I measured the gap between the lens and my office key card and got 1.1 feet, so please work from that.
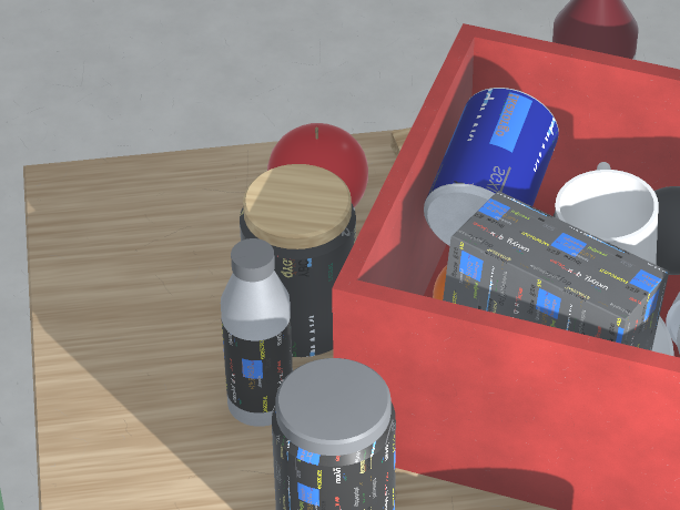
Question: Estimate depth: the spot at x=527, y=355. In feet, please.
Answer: 4.7 feet

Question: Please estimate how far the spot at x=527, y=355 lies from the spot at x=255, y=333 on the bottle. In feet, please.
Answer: 0.7 feet

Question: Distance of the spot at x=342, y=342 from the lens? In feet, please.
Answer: 4.9 feet

